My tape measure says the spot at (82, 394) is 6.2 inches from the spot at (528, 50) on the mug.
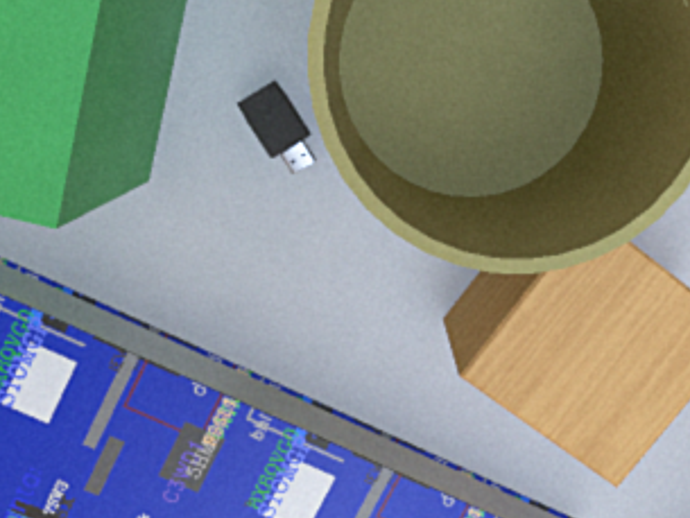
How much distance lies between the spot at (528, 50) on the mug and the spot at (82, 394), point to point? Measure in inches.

6.2 inches

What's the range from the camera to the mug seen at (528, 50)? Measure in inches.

About 9.6 inches

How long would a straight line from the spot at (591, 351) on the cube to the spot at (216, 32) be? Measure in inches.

About 5.4 inches

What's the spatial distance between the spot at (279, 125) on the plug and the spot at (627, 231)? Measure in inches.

About 4.5 inches

